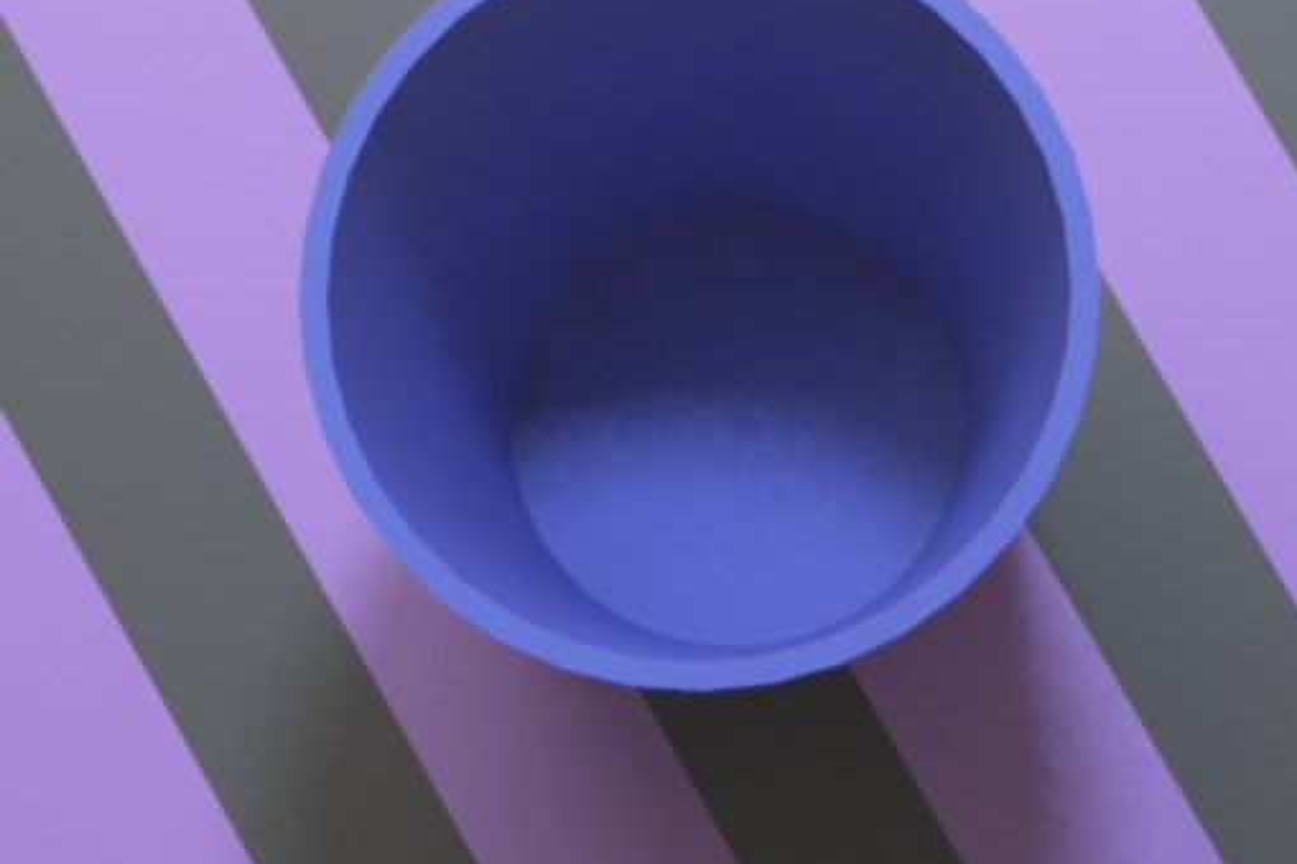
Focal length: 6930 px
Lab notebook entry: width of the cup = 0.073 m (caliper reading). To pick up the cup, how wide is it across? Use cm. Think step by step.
True size = 7.3 cm (from the question)
No estimate is needed, so the answer is 7.3 cm.
